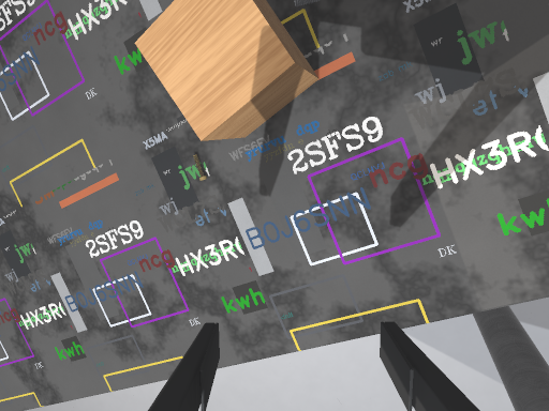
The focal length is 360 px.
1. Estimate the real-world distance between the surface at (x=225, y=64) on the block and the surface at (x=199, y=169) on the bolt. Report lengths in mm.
About 88 mm.
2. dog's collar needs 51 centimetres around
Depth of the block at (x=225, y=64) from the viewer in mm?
About 160 mm.
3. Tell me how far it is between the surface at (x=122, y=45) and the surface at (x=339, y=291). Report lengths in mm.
About 212 mm.
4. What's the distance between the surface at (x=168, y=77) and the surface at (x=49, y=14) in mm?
About 149 mm.
